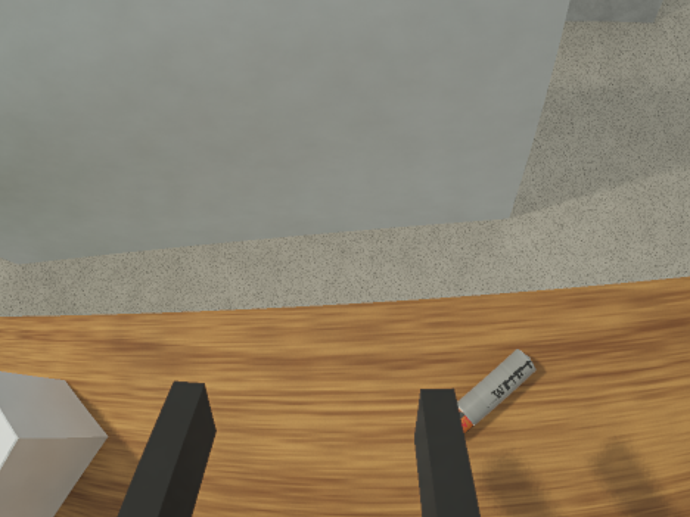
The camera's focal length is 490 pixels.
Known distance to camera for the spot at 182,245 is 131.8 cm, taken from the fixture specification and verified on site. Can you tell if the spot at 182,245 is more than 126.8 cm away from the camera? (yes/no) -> yes
